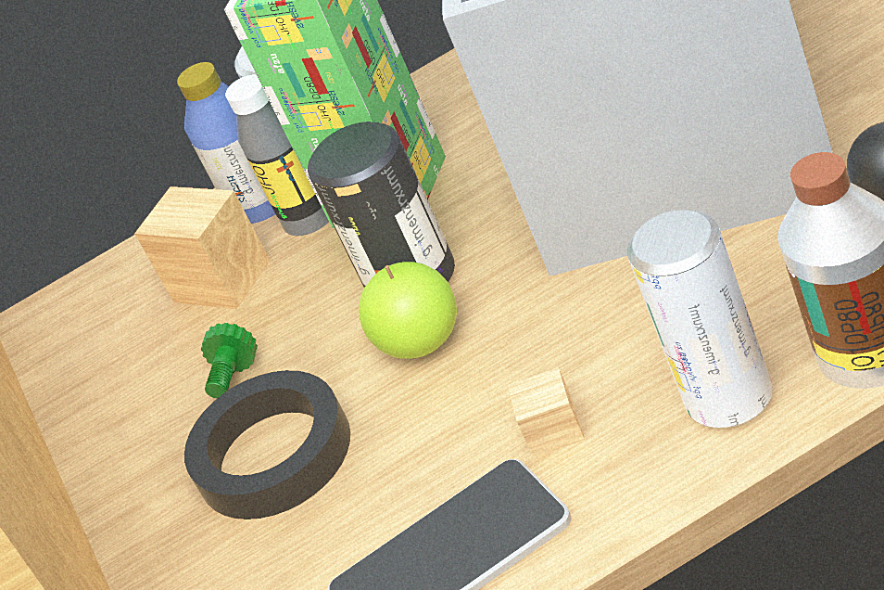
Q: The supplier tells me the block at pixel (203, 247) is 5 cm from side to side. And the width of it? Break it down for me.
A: Physical span = 5.0 cm (from the question)
So the width is 5.0 cm.
